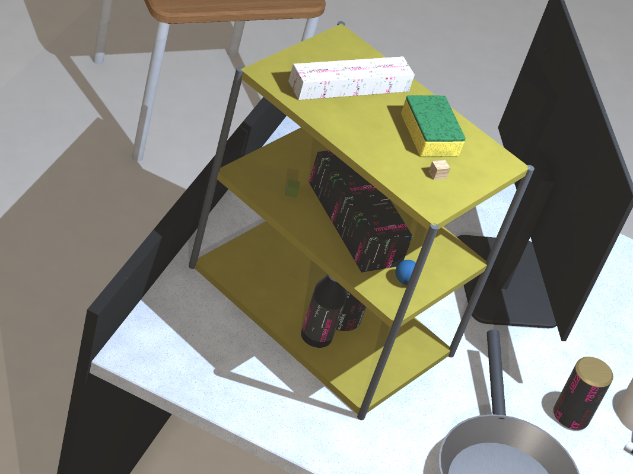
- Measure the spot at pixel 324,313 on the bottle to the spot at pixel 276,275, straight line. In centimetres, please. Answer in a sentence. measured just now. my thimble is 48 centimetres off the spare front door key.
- A string stretched from the spot at pixel 324,313 on the bottle to the spot at pixel 276,275 would measure 19 centimetres.
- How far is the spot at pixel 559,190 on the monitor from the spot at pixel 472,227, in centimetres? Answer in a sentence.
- Between the spot at pixel 559,190 on the monitor and the spot at pixel 472,227, the distance is 35 centimetres.
